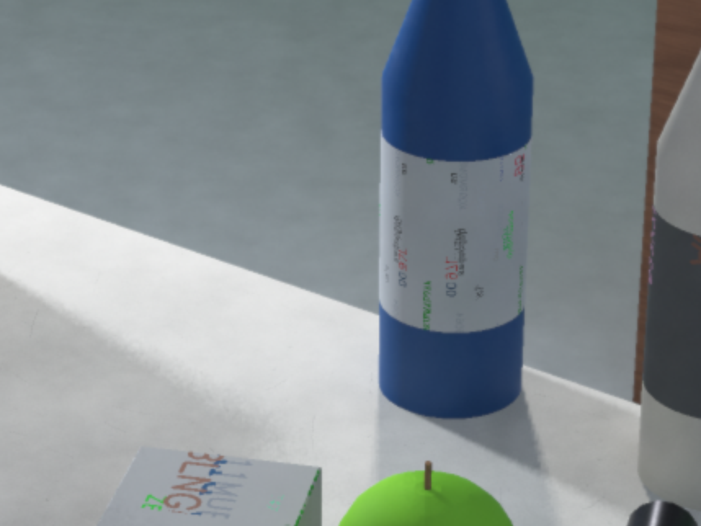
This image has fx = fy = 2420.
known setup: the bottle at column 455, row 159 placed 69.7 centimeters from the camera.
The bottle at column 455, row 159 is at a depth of 69.7 centimeters.
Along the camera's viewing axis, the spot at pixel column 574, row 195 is 251.8 centimeters out.
